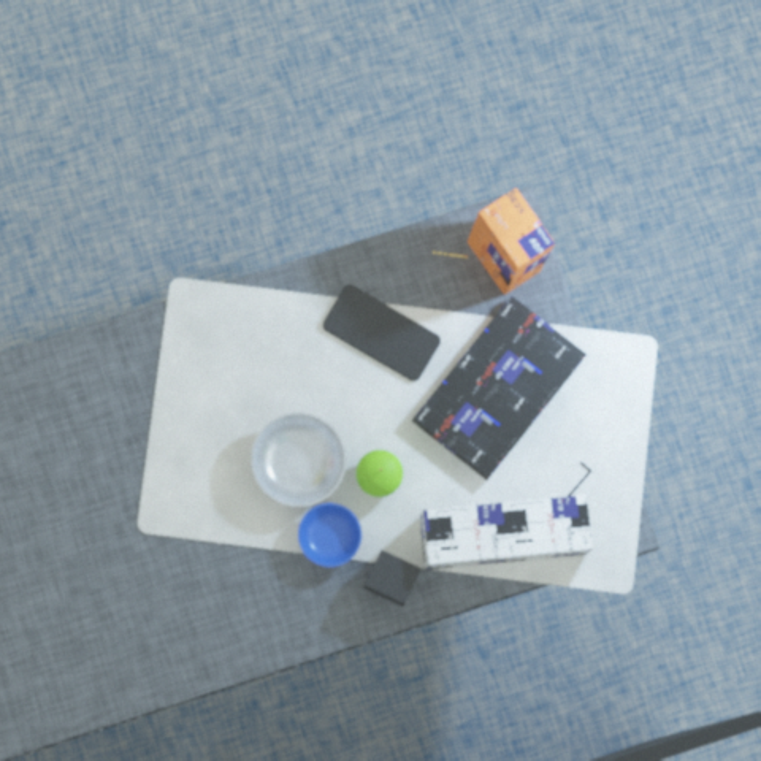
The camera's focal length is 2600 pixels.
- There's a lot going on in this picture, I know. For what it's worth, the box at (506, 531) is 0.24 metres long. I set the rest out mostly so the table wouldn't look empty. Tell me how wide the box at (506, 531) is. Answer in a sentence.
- Edge to edge, the box at (506, 531) spans 0.08 metres.
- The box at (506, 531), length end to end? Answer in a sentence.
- The longest visible dimension of the box at (506, 531) is 0.24 metres.
